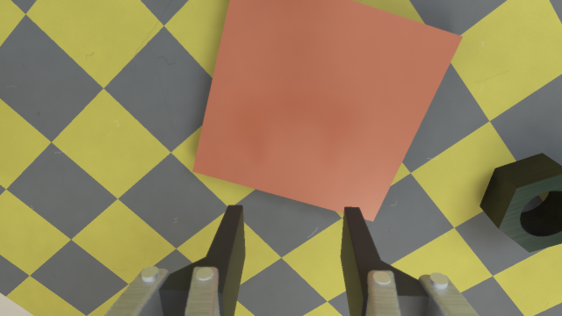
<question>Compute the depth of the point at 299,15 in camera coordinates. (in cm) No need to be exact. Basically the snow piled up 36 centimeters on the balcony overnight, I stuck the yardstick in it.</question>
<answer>15 centimeters</answer>
